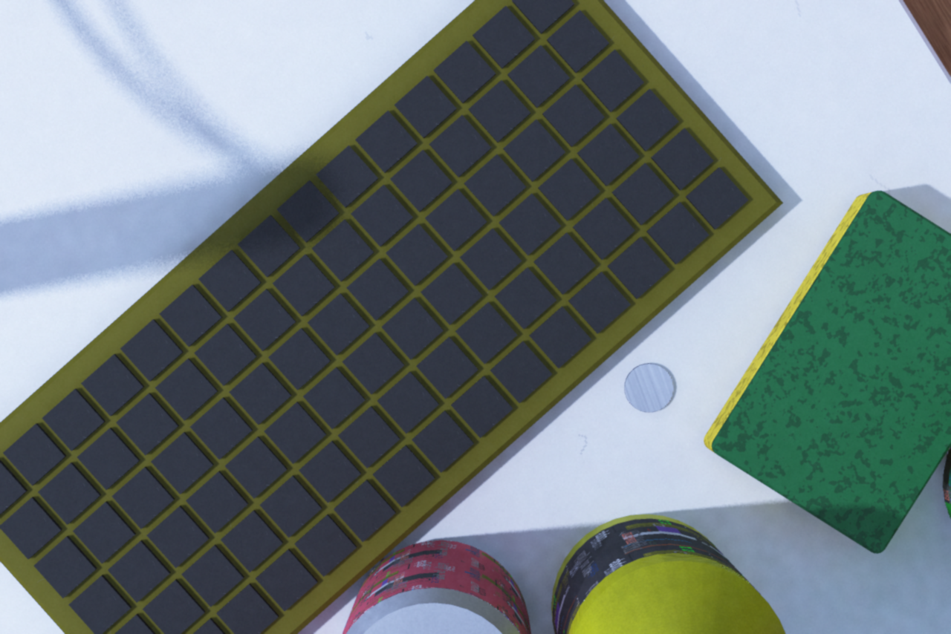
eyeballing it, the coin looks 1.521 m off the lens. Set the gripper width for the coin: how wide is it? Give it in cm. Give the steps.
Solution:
Distance: about 70.4 cm
Endpoints: (631, 370), (666, 405)
Span in the image = sqrt((666 - 631)^2 + (405 - 370)^2) = 49 px
Focal length: about 1900 px
Actual span = distance * span in the image / focal length = 70.4 * 49 / 1900 = 1.8 cm
